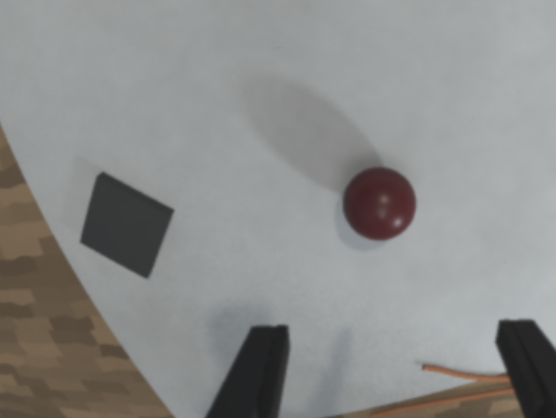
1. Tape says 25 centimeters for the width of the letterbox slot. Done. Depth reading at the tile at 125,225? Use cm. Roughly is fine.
Close to 26 centimeters.
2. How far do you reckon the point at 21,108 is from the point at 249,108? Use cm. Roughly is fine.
I get 15 centimeters.
